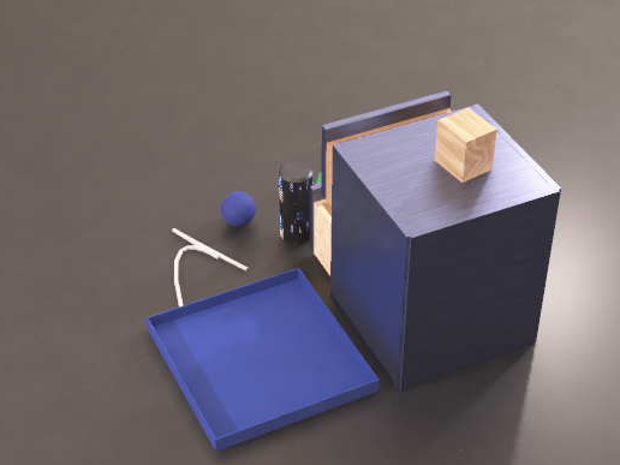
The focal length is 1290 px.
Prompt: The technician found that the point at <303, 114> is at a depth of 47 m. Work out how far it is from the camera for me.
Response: It looks closer to 2.35 m, so I'd double-check that 47 m.

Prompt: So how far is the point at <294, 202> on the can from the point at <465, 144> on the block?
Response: 0.4 m

